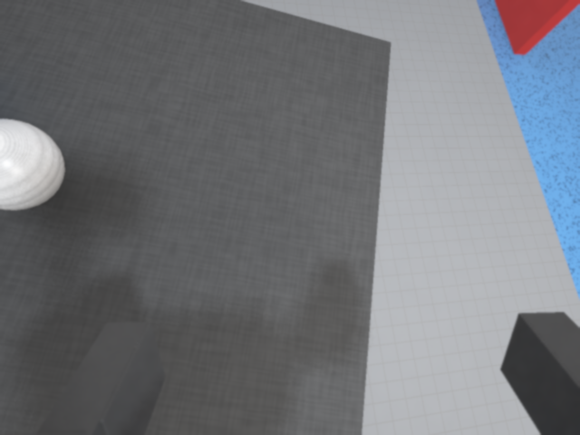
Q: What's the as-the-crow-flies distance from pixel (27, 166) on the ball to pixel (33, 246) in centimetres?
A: Approximately 4.5 centimetres.
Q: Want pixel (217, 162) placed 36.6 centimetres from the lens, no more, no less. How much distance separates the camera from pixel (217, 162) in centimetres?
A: Approximately 21.4 centimetres.
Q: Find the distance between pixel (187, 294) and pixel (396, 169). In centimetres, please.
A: Approximately 15 centimetres.
